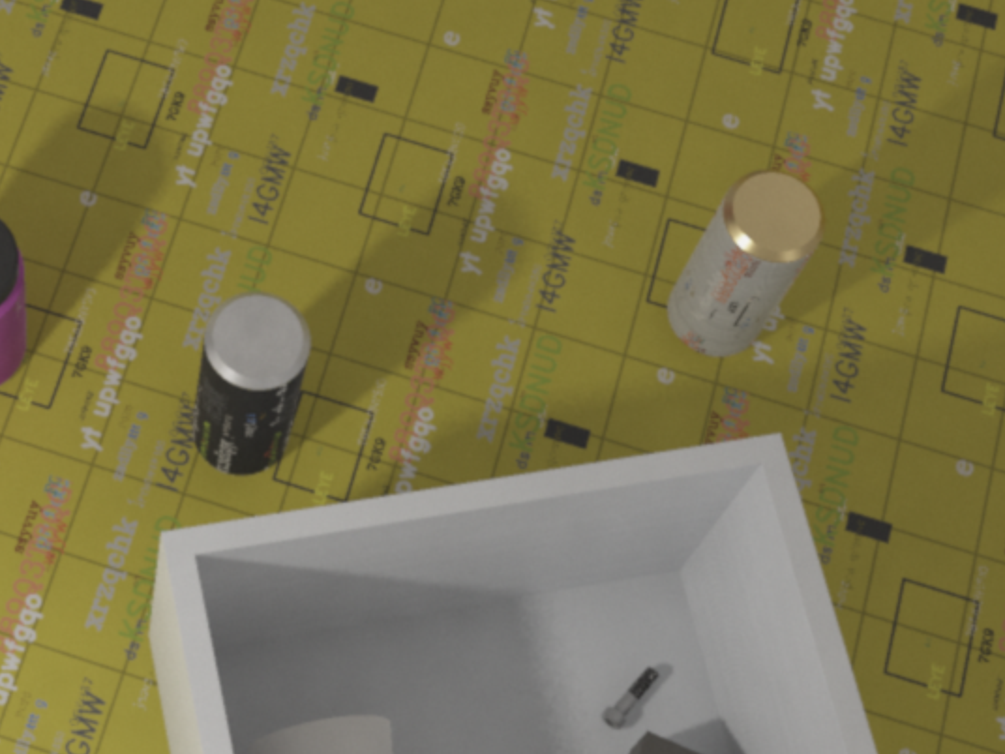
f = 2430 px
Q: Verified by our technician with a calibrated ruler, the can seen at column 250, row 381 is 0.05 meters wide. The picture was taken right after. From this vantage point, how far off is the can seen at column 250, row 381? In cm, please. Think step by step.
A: Real span = 5.0 cm (as stated)
Edges: (199, 372), (298, 395)
Span in pixels = √((298 - 199)² + (395 - 372)²) = 102 px
Distance = focal length × real span / span in pixels = 2430 × 5.0 / 102 = 119.1 cm
